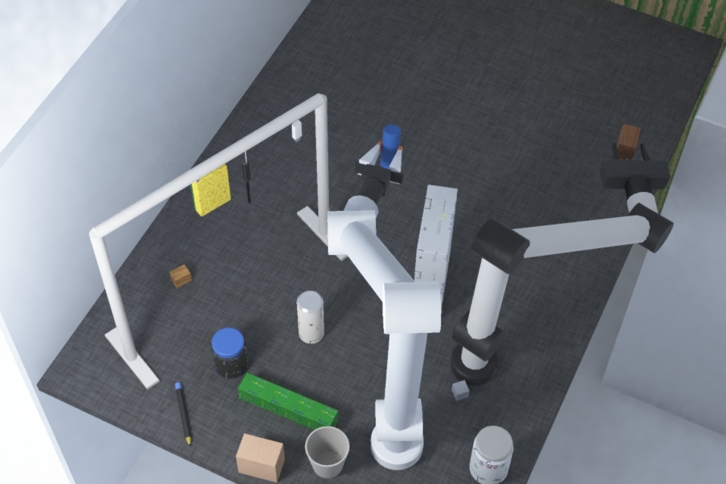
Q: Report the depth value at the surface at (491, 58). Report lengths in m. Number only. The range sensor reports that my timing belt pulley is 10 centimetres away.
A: 3.11
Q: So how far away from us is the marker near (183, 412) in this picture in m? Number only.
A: 2.54
